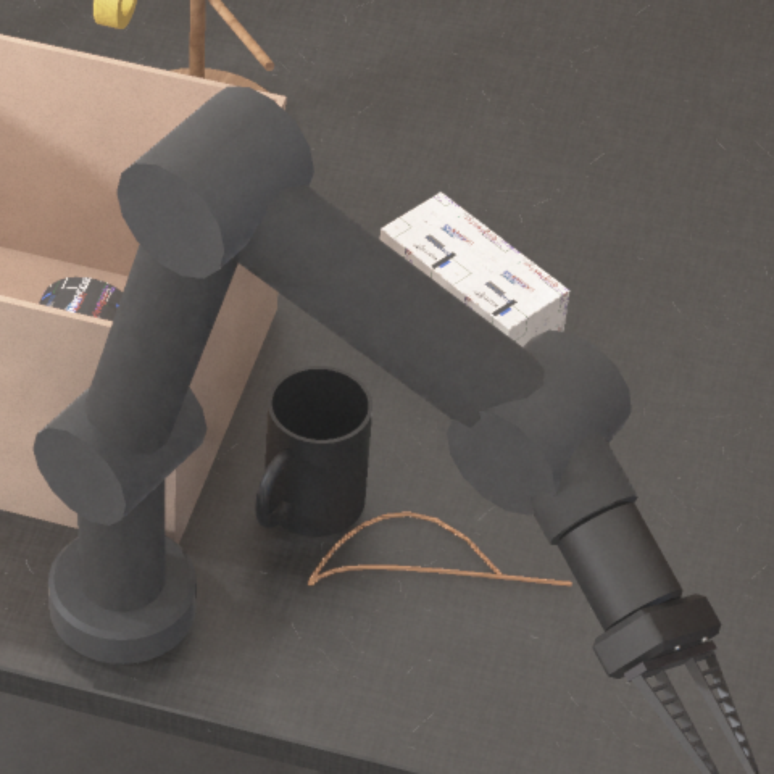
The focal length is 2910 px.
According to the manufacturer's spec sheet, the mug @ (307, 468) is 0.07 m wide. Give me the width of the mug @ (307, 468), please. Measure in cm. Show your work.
Actual size ≈ 7.0 cm (from the question)
Answer: 7.0 cm
